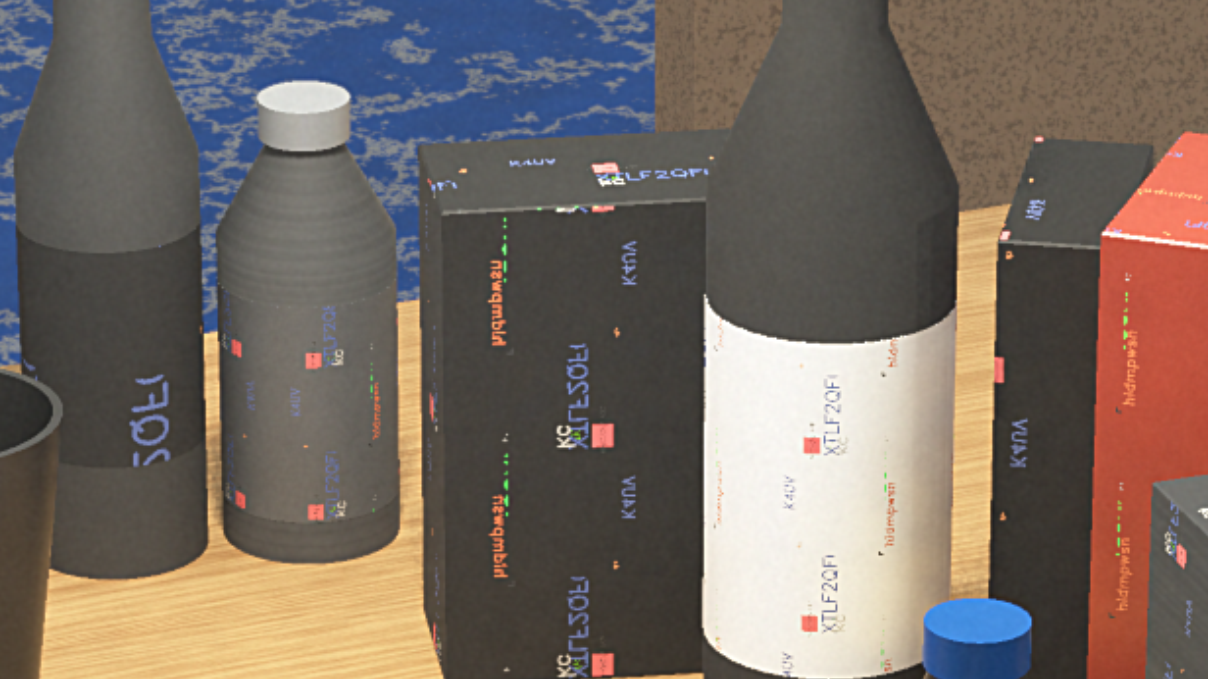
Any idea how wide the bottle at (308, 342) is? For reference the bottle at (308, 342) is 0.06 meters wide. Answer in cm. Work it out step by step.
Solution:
True span ~ 6.0 cm (your figure)
No estimate is needed, so the answer is 6.0 cm.
